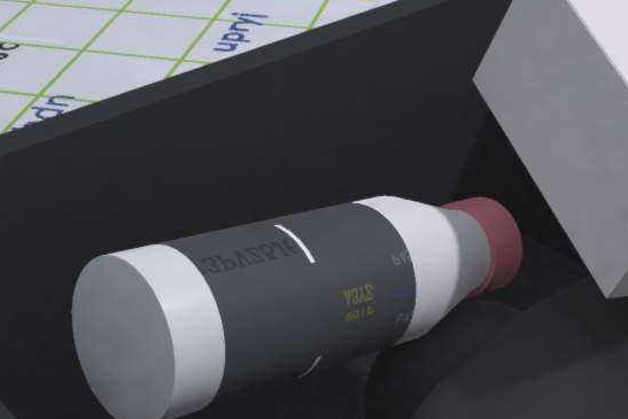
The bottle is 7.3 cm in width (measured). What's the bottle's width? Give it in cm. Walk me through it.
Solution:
True span: about 7.3 cm (given)
Answer: 7.3 cm
